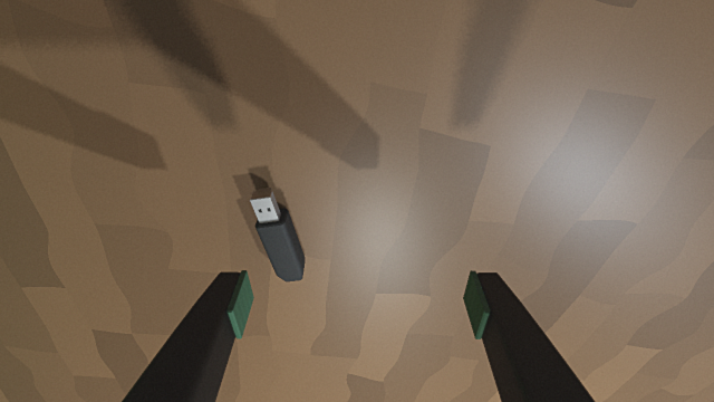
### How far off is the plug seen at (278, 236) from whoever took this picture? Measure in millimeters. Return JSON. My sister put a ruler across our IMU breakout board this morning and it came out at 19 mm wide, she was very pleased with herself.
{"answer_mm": 142}

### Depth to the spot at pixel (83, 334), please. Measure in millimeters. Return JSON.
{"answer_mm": 200}

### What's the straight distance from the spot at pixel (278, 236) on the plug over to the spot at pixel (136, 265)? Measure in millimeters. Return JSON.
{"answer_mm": 80}

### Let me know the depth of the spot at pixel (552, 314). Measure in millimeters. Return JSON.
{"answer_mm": 189}

